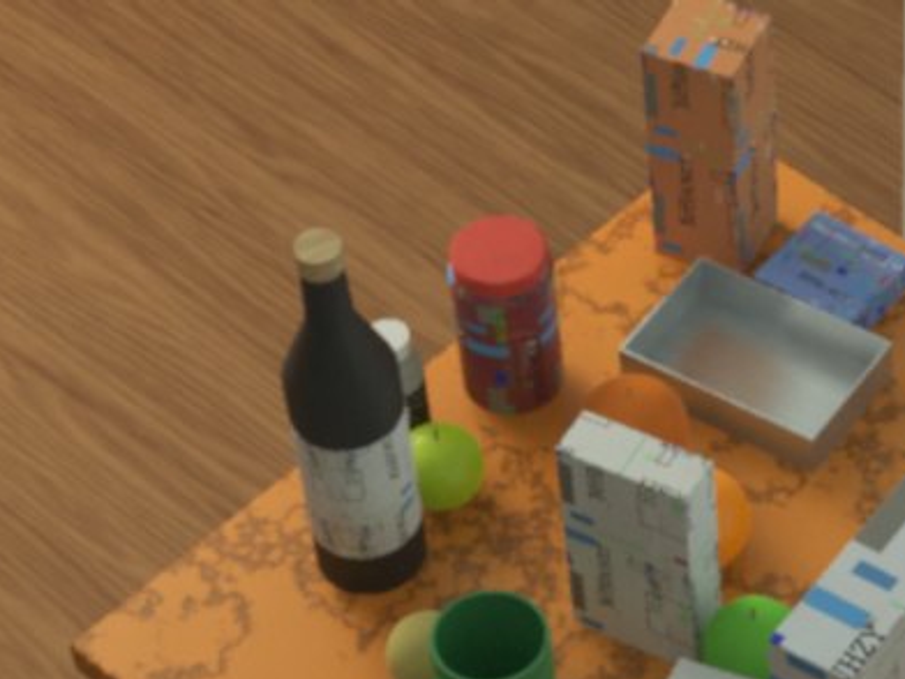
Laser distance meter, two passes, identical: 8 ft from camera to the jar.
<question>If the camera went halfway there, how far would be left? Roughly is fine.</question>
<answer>4 ft.</answer>
